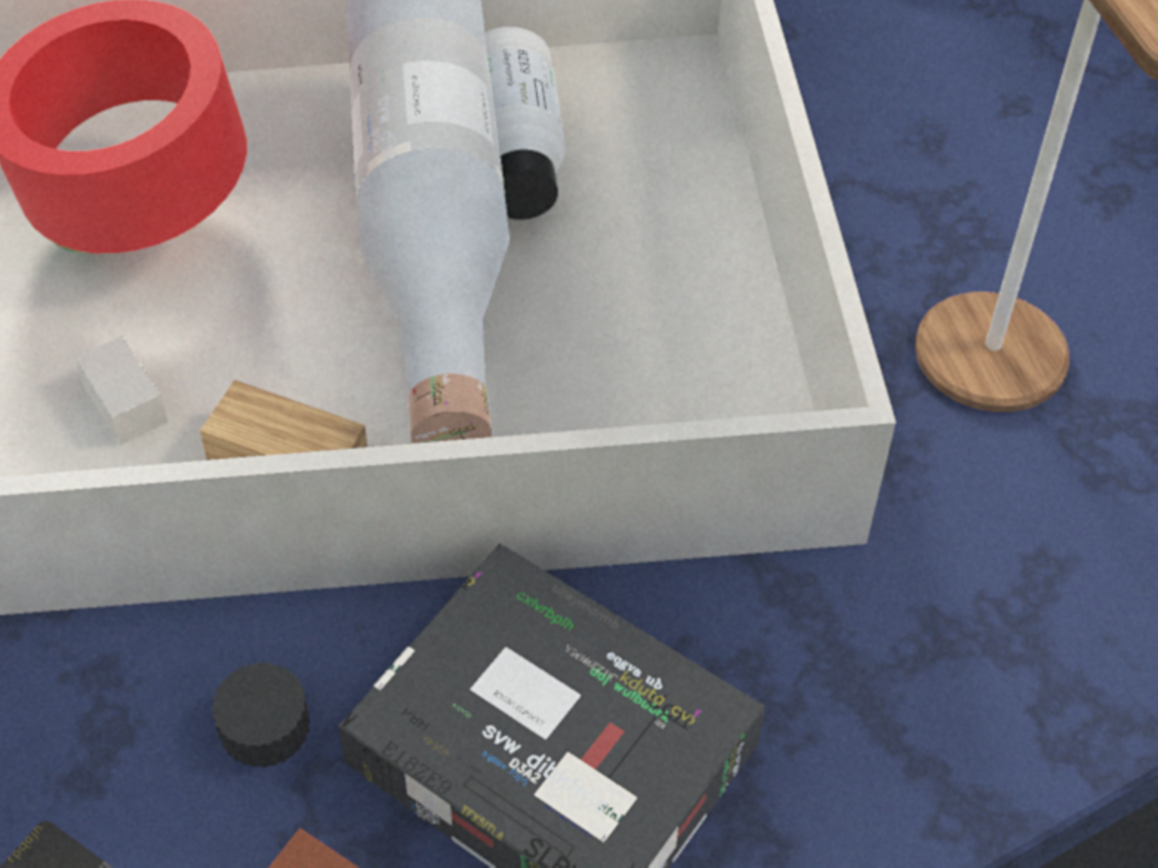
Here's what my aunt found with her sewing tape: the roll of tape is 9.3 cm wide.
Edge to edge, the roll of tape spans 9.3 cm.
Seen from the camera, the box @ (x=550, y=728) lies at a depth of 58.3 cm.
